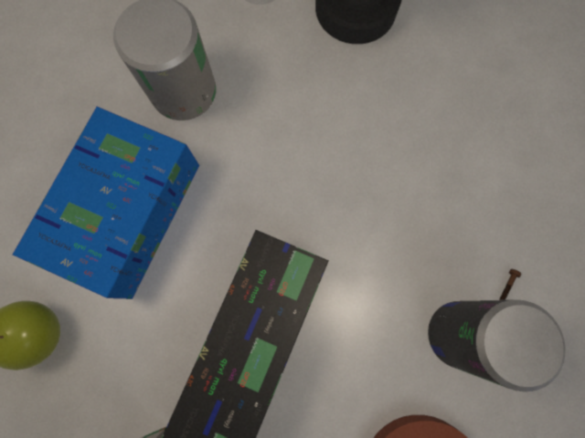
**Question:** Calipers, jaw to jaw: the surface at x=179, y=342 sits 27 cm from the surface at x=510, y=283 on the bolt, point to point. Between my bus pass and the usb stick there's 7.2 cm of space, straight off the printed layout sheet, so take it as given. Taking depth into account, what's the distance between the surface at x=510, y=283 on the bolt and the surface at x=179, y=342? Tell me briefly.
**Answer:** No need to estimate: it's 27 cm.

